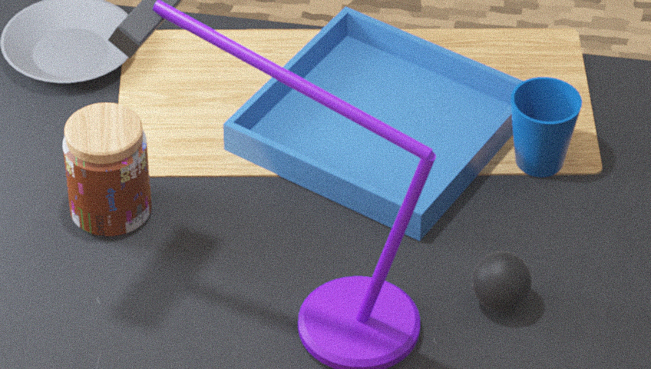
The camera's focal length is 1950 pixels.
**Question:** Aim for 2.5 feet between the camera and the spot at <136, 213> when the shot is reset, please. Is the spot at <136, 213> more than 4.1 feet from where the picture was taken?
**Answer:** yep

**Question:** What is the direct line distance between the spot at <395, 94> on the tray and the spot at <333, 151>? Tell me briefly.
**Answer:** Close to 0.4 feet.

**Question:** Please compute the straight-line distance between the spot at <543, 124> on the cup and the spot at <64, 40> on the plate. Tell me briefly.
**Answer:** 1.8 feet

